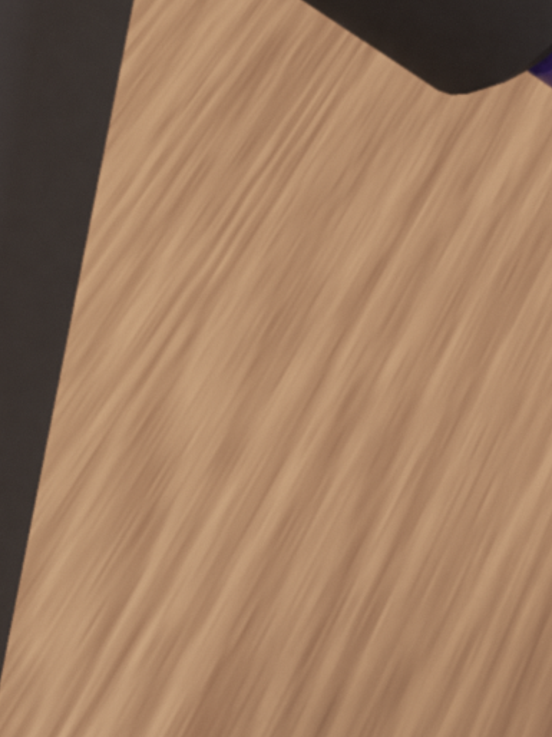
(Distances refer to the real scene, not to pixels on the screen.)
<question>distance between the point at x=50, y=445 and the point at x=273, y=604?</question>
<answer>4.6 in</answer>
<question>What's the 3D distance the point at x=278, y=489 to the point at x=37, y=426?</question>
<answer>16.8 in</answer>
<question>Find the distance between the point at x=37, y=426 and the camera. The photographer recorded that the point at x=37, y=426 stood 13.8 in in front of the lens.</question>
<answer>13.8 in</answer>
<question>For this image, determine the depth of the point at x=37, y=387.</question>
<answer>13.3 in</answer>
